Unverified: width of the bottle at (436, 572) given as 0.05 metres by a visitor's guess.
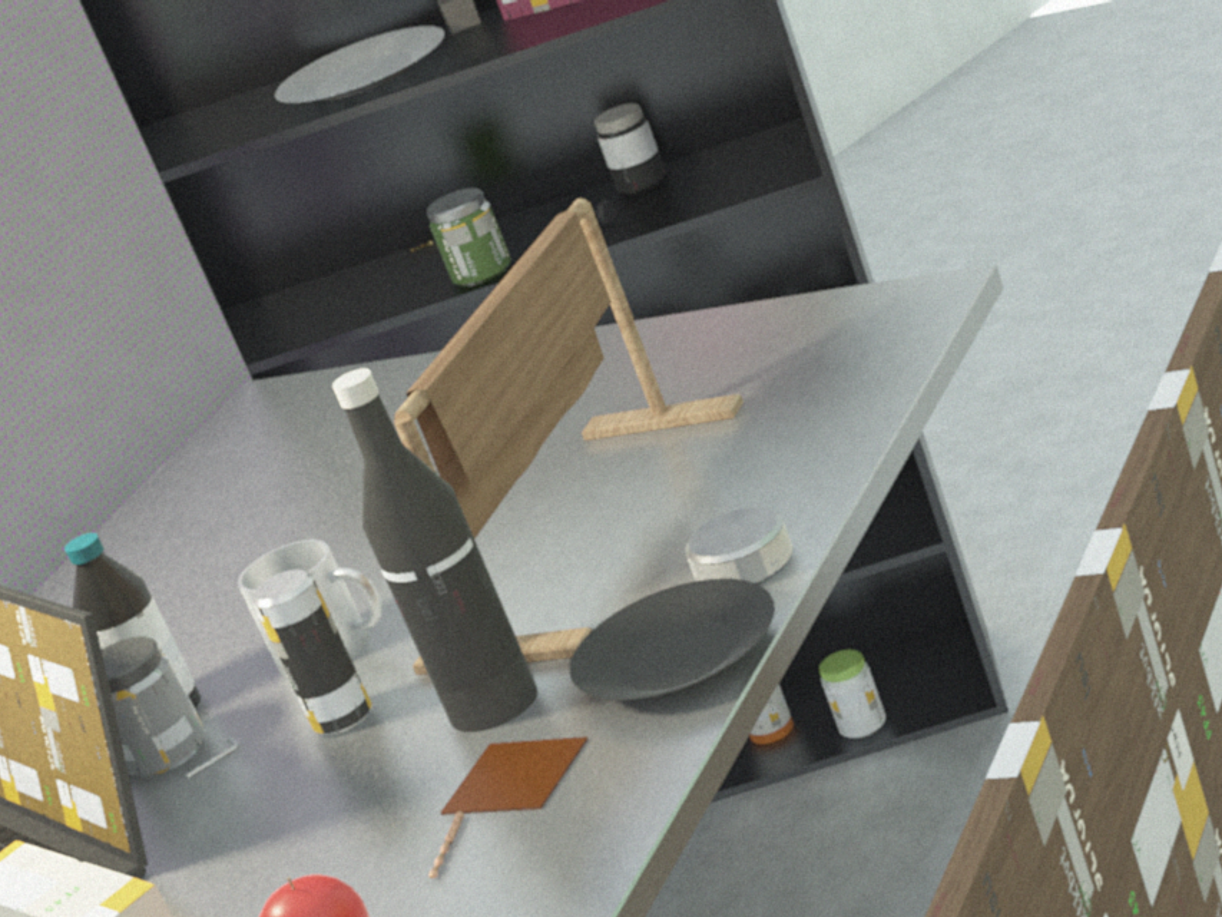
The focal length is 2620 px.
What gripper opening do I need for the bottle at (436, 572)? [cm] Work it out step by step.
Depth ≈ 202.1 cm
Edges: (381, 567), (470, 529)
Size in the image = √((470 - 381)² + (567 - 529)²) = 97 px
Actual size = depth · size in the image / focal length = 202.1 · 97 / 2620 = 7.5 cm
